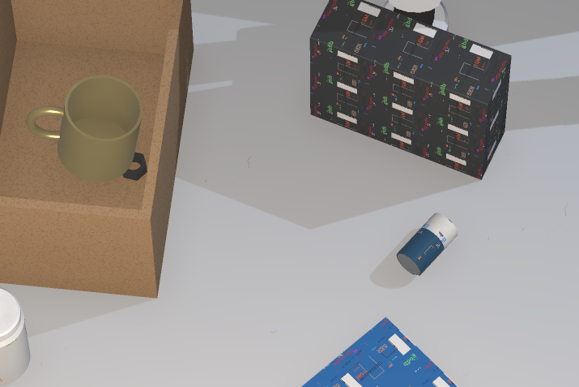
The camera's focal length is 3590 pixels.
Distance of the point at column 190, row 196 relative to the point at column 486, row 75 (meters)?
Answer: ~0.35 meters
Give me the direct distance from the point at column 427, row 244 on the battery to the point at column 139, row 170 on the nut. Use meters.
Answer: My estimate is 0.31 meters.
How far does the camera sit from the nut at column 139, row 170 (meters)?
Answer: About 3.76 meters from the camera.
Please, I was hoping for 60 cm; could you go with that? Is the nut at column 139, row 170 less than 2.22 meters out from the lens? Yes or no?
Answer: No
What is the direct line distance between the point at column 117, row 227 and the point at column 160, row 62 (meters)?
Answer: Estimated: 0.31 meters.
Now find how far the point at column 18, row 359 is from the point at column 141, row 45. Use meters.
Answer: Somewhere around 0.4 meters.
